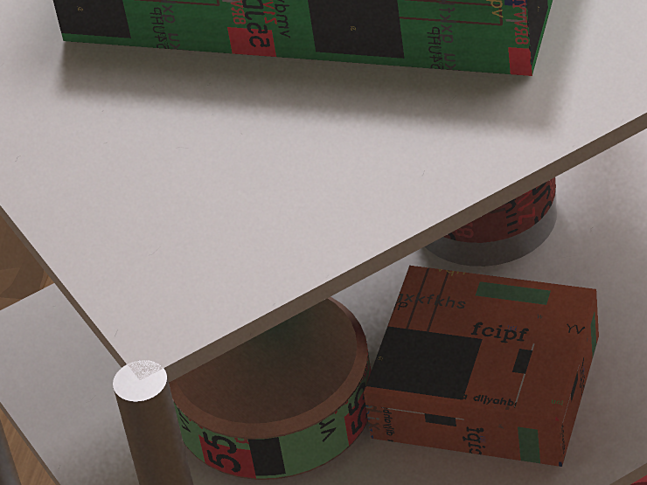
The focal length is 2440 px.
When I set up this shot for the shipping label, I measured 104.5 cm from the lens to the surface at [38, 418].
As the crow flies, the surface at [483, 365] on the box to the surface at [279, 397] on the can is 8.5 cm.
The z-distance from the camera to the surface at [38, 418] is 104.5 cm.
